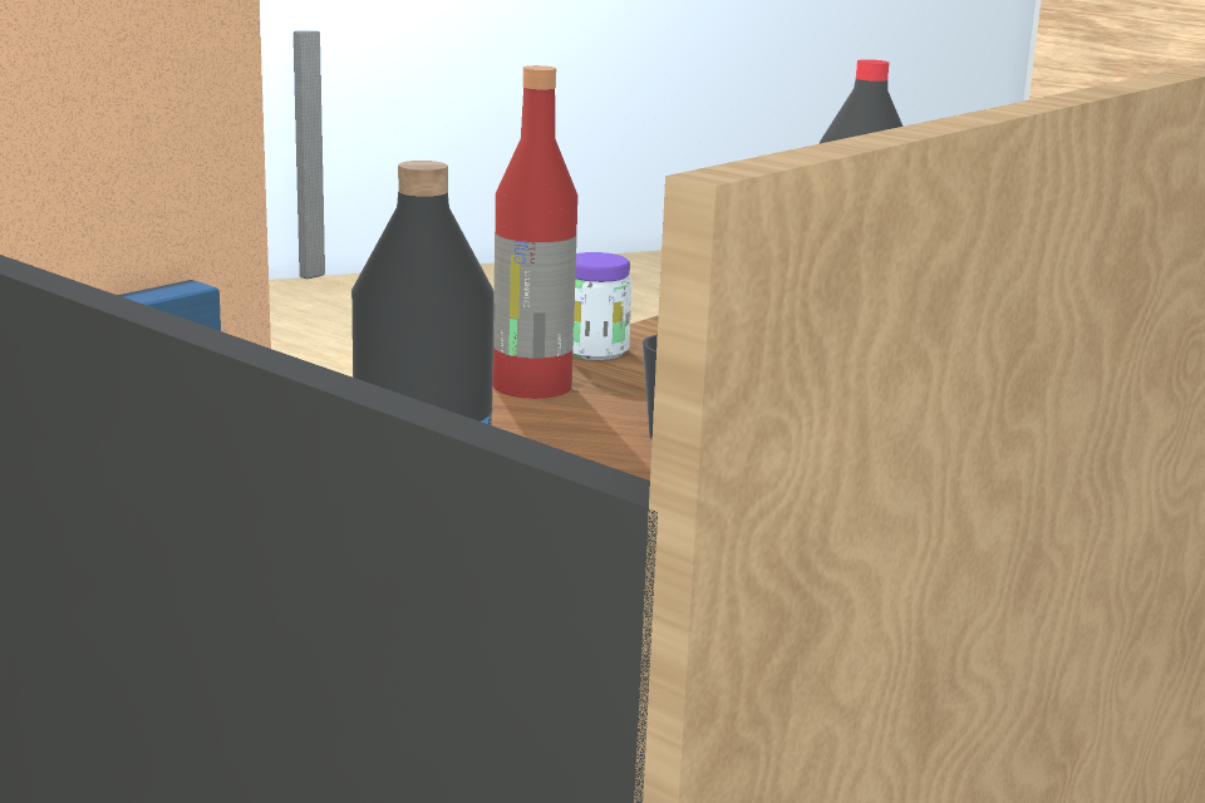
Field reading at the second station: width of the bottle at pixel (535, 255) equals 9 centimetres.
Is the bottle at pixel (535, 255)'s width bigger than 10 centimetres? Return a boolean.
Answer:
False
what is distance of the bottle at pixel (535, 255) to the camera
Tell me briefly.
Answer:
That's 177 centimetres.
